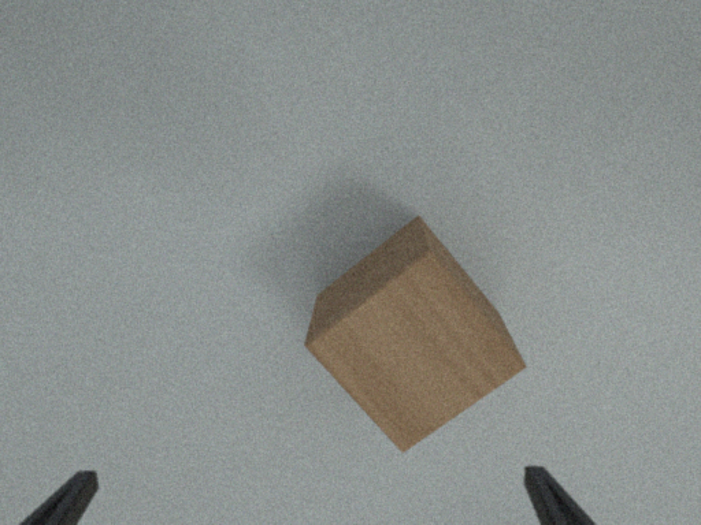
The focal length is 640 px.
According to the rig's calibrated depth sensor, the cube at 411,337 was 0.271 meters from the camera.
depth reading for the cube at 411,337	0.271 meters
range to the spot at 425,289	0.265 meters
